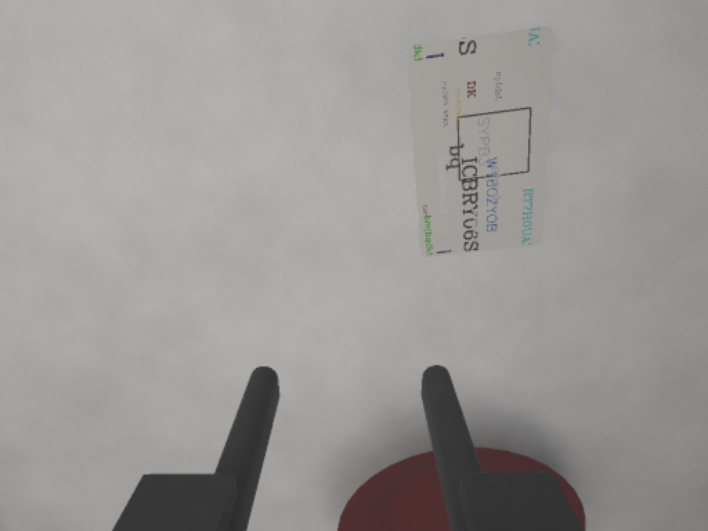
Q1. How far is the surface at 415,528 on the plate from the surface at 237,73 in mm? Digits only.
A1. 269

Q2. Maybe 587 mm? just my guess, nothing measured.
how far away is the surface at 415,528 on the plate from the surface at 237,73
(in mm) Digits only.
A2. 269

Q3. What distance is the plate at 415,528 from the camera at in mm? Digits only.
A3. 258

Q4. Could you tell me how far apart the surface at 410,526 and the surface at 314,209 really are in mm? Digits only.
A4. 206

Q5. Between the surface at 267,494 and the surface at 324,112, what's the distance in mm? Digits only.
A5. 222

